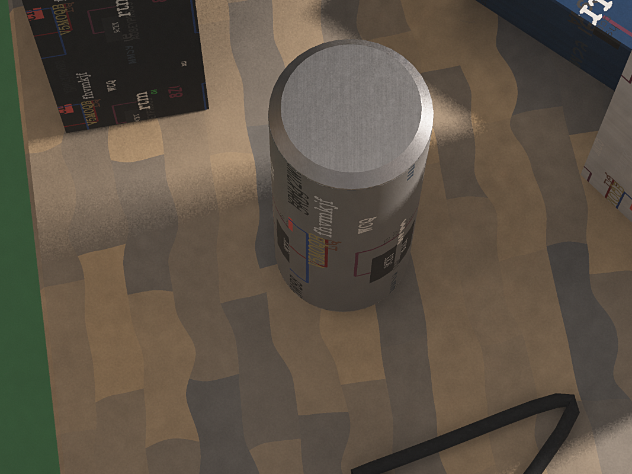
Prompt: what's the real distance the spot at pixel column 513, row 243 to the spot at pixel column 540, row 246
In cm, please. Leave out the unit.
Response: 1.1

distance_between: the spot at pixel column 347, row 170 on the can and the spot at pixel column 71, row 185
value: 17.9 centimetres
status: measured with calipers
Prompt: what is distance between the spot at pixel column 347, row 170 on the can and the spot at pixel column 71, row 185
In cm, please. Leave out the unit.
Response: 17.9

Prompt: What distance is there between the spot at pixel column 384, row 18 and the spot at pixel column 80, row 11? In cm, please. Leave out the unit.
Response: 15.7

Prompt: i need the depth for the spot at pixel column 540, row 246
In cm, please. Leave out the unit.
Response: 64.5

